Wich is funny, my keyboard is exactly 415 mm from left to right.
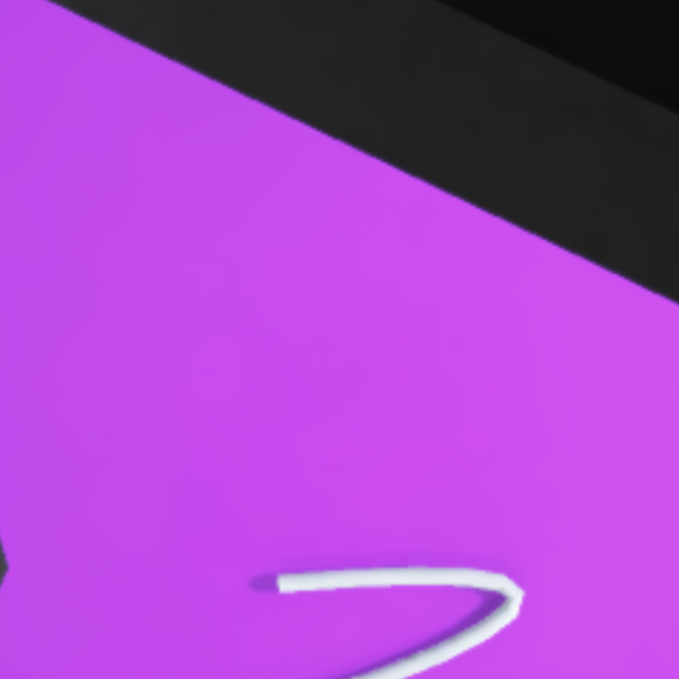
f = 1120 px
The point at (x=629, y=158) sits 1111 mm from the camera.
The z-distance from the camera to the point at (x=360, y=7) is 1120 mm.
